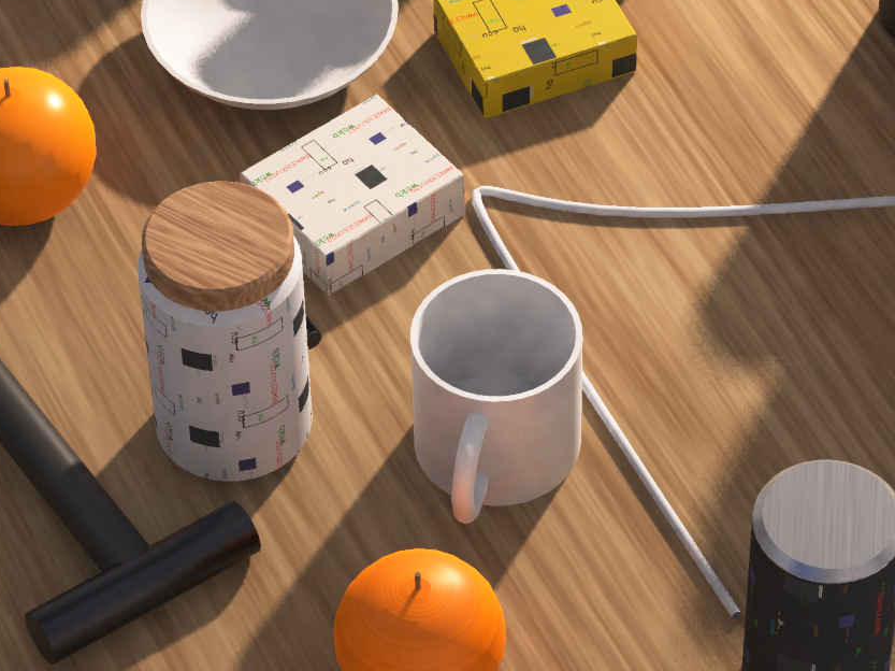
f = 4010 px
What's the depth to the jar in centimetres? about 180cm
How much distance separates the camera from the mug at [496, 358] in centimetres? about 192cm
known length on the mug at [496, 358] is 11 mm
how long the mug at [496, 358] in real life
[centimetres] About 11cm, going by the photo. Is 11 mm a typo?
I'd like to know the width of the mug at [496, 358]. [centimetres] about 8cm
